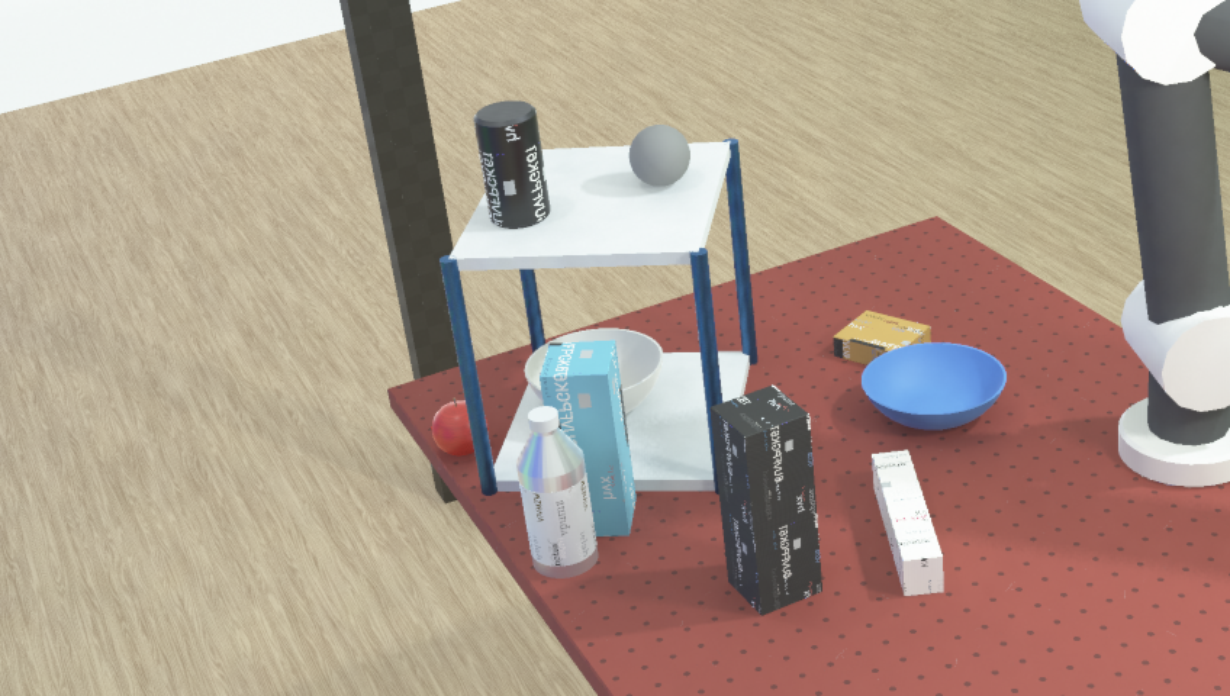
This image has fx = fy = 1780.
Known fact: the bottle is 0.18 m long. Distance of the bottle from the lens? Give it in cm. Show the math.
True size ≈ 18.0 cm (as stated)
Opposite edges: (541, 406), (569, 577)
Apparent size = √((569 − 541)² + (577 − 406)²) = 173 px
Depth = focal length × true size ÷ apparent size = 1780 × 18.0 ÷ 173 = 185.2 cm
